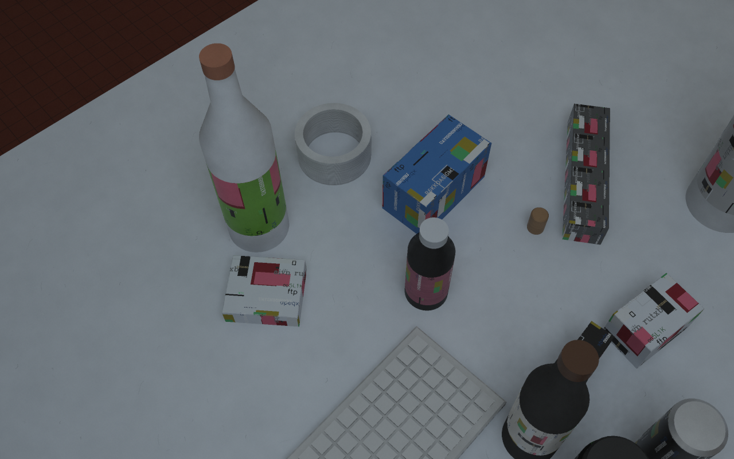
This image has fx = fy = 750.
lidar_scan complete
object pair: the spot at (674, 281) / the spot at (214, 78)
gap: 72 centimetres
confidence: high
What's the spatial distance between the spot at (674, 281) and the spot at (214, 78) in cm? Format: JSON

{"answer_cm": 72}

